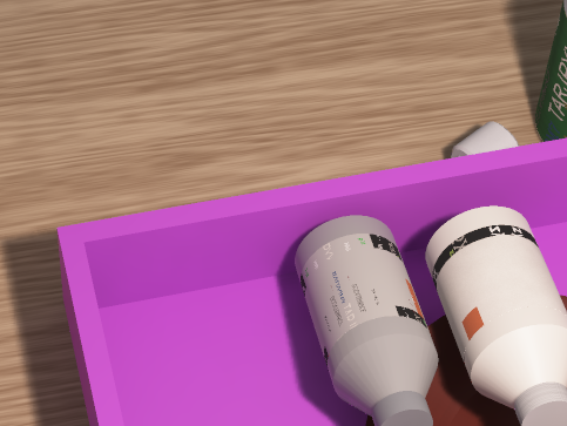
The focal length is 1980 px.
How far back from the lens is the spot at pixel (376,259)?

109.5 cm

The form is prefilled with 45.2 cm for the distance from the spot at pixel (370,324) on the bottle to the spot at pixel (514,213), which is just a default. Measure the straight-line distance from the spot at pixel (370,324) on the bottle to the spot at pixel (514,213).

11.6 cm

